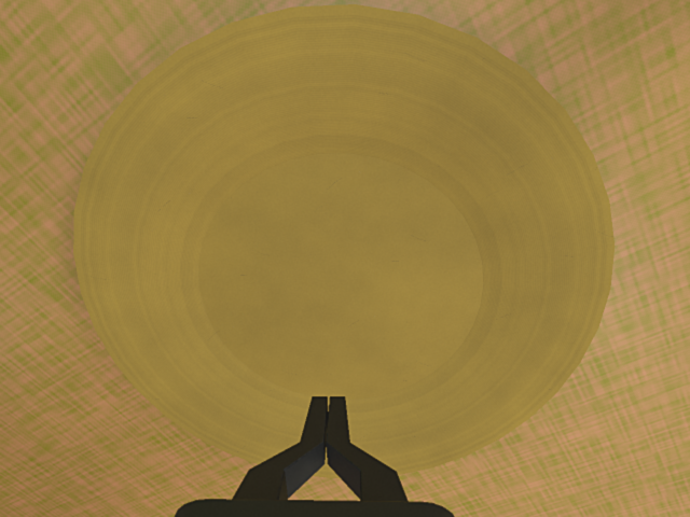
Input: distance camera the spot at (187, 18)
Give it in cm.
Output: 16.2 centimetres
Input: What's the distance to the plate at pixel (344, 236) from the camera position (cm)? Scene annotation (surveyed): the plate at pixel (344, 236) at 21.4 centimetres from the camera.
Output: 21.4 centimetres
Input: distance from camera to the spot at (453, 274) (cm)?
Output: 22.2 centimetres
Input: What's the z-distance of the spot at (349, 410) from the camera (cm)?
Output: 26.8 centimetres
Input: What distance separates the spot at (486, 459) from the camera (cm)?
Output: 29.5 centimetres
